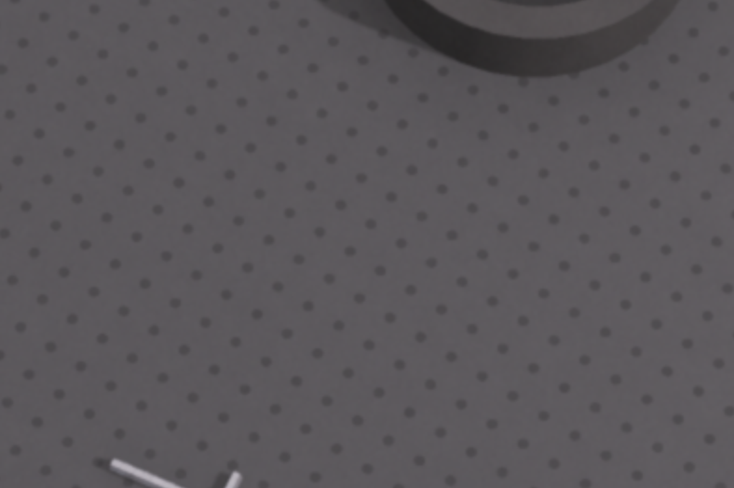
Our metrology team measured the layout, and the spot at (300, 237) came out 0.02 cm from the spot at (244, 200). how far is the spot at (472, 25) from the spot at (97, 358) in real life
0.14 metres
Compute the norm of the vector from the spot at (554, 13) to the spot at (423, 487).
0.14 metres
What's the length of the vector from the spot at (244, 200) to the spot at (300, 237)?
0.02 cm can't be right. It looks like about 0.02 metres.
